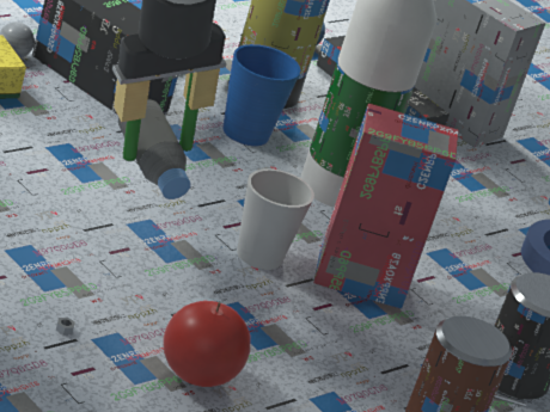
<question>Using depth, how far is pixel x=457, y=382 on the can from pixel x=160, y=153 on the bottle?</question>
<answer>Around 0.37m.</answer>
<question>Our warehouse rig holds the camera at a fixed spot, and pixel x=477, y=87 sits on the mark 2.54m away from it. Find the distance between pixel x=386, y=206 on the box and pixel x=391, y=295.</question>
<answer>It comes to 0.11m.</answer>
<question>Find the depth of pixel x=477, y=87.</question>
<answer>You said it's 2.54m.</answer>
